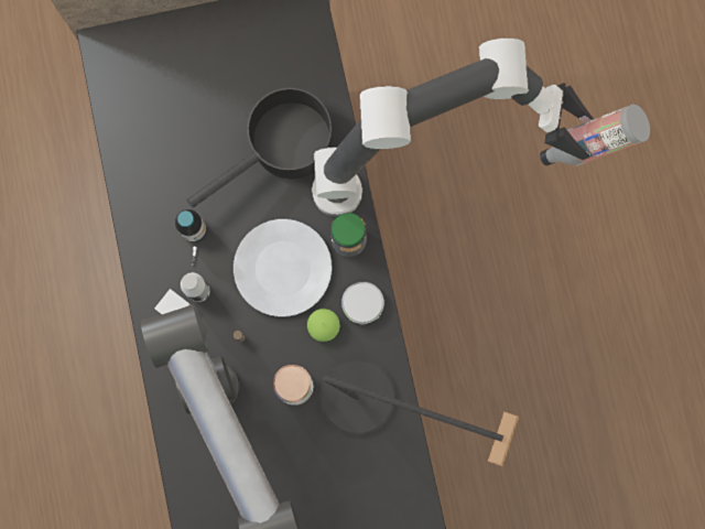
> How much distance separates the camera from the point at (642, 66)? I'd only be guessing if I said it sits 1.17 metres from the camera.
Looks like 3.66 metres.
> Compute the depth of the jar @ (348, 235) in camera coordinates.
I'd estimate 2.51 metres.
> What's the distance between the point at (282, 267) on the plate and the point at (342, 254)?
Somewhere around 0.13 metres.
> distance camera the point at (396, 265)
Estimated at 3.58 metres.
